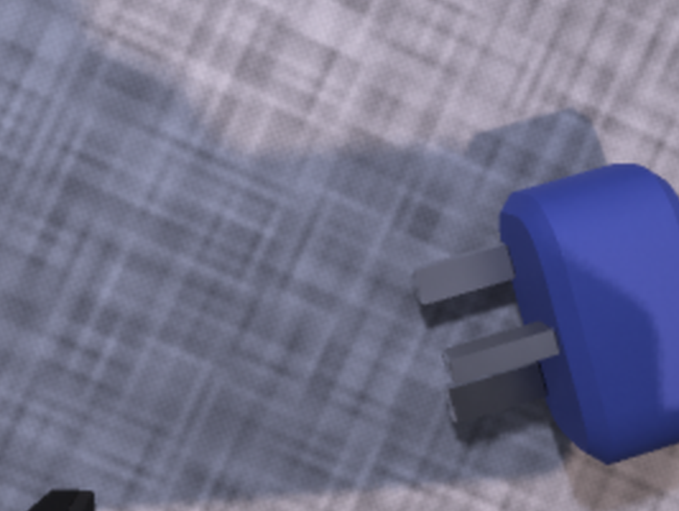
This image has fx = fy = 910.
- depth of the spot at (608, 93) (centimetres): 16.8
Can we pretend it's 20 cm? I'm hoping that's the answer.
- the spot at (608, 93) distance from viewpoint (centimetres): 16.8
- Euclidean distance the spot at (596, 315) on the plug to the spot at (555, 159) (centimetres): 4.1
